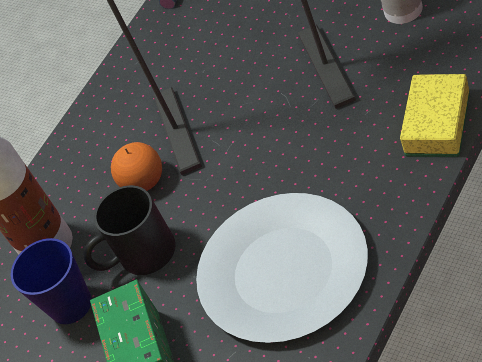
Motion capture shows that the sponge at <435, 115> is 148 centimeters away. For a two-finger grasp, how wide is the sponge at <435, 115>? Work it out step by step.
Distance from the camera ~ 148.0 cm, as given
Endpoints: (405, 110), (465, 120)
Size in the image = sqrt((465 - 405)**2 + (120 - 110)**2) = 61 px
Focal length ~ 1150 px
Actual size = distance from the camera * size in the image / focal length = 148.0 * 61 / 1150 = 7.9 cm
